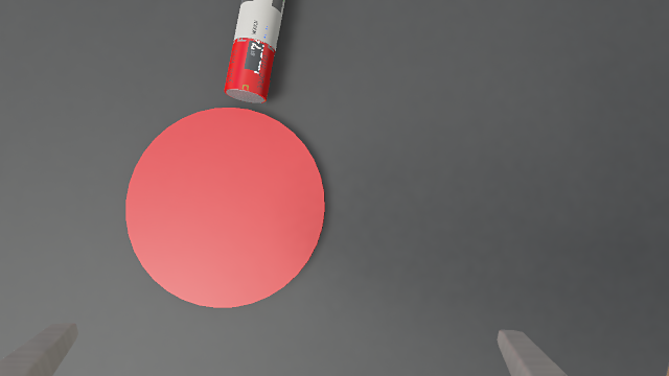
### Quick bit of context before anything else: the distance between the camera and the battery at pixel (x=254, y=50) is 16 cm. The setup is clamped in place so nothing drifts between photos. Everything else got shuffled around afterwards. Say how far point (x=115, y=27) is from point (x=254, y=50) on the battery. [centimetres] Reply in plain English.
Measured in 3D, the distance from point (x=254, y=50) on the battery to point (x=115, y=27) is 6.6 cm.

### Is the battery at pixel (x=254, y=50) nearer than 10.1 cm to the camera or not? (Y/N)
N.

